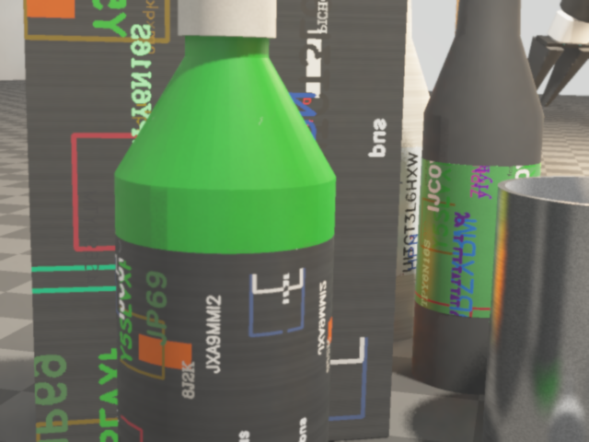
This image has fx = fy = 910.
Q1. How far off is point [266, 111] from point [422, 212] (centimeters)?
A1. About 21 centimetres

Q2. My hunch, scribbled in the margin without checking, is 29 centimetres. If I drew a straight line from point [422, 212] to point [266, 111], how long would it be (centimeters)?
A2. About 21 centimetres

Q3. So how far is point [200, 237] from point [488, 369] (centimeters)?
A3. About 17.5 centimetres

